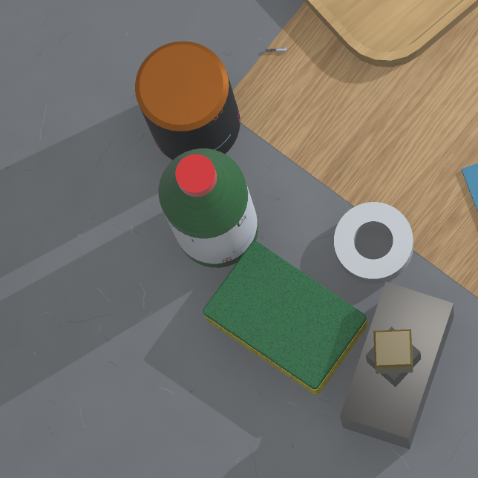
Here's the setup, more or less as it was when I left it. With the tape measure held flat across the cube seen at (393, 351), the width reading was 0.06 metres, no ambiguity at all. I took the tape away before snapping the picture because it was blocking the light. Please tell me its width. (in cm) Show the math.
Real size ≈ 6.0 cm, as given
No estimate is needed, so the answer is 6.0 cm.
